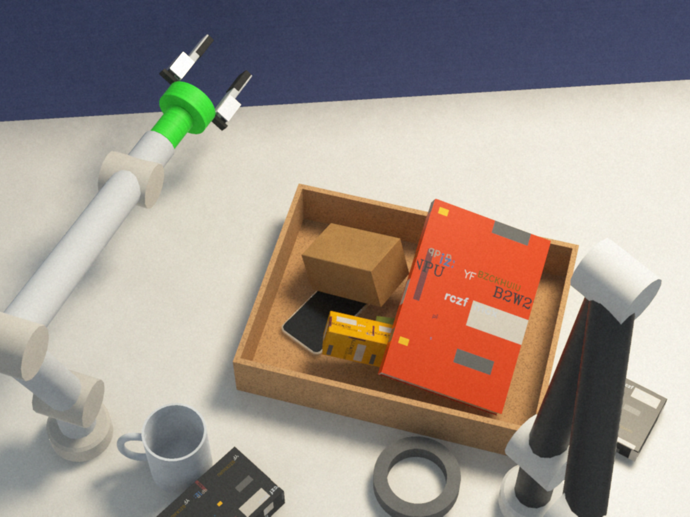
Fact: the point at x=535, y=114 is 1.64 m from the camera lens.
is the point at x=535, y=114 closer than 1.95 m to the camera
Yep.
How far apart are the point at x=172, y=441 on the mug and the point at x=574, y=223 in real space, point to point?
0.51 m.
